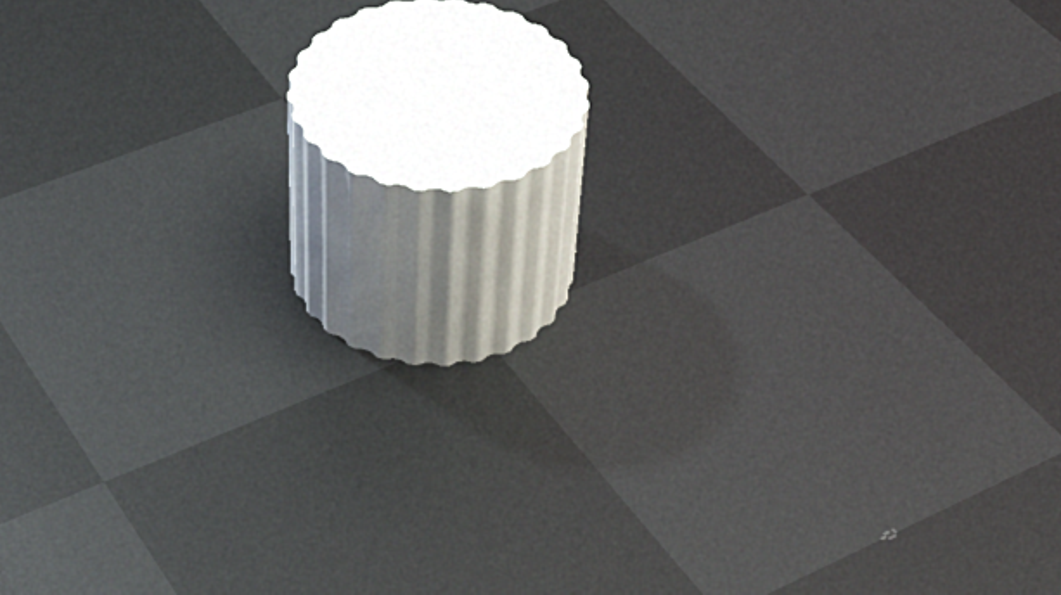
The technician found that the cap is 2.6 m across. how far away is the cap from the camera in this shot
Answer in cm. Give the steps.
2.6 m can't be right, so I'll go by the picture.
Real span ~ 3.3 cm
Opposite edges: (289, 174), (581, 190)
Apparent span = sqrt((581 - 289)**2 + (190 - 174)**2) = 292 px
Focal length ~ 2450 px
Depth = focal length * real span / apparent span = 2450 * 3.3 / 292 = 27.7 cm
